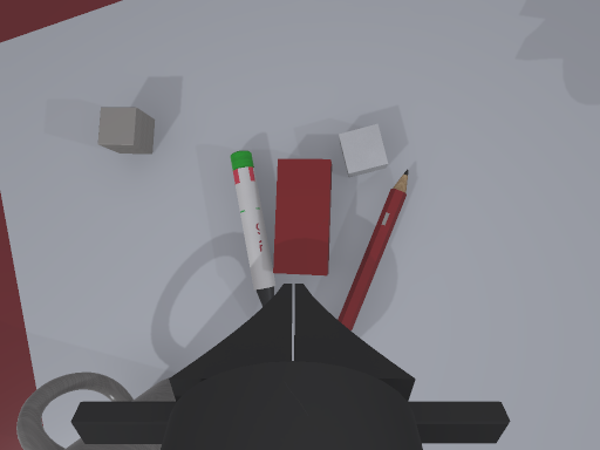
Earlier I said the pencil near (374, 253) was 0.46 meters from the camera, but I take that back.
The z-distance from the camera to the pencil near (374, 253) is 0.239 meters.
